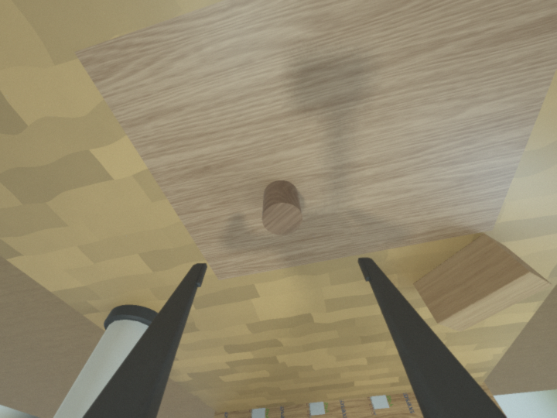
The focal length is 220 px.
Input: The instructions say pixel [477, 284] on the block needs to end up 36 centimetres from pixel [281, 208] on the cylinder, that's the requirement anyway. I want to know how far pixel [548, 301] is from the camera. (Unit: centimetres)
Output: 183.3 centimetres
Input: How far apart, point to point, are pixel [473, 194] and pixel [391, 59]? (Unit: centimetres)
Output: 18.6 centimetres
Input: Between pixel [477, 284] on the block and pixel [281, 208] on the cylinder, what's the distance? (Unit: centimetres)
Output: 27 centimetres
